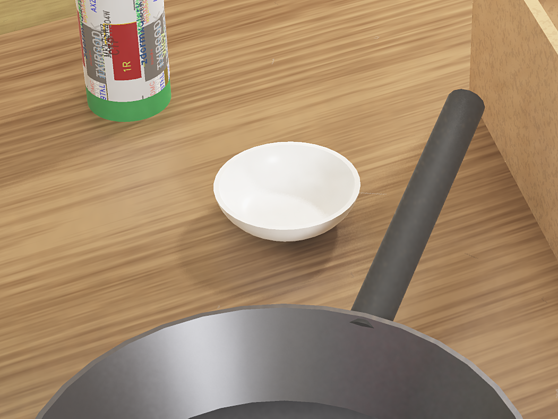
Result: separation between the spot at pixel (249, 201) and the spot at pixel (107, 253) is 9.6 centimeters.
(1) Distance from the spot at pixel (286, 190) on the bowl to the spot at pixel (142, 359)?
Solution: 21.1 centimeters
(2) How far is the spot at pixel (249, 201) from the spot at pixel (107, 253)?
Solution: 9.6 centimeters
